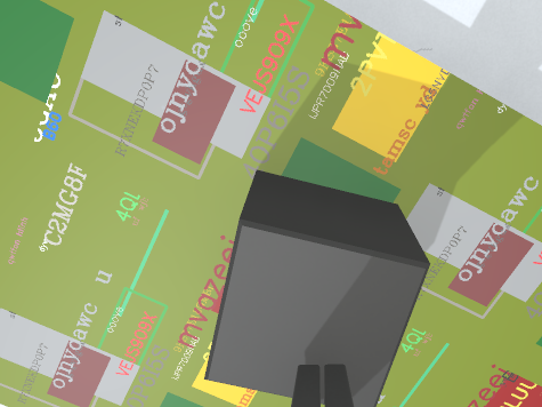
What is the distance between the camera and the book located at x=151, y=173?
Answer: About 5.9 inches.
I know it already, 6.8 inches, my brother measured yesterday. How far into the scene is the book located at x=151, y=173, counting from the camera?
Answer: 6.8 inches.
